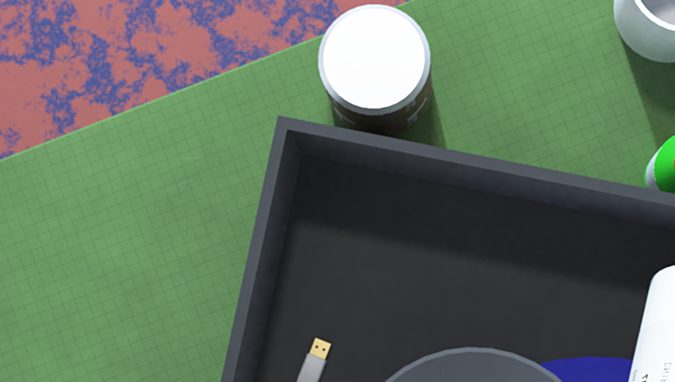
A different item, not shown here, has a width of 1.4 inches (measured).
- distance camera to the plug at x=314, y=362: 48.5 inches
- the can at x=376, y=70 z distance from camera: 45.5 inches
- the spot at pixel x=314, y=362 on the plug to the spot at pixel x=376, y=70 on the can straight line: 8.6 inches
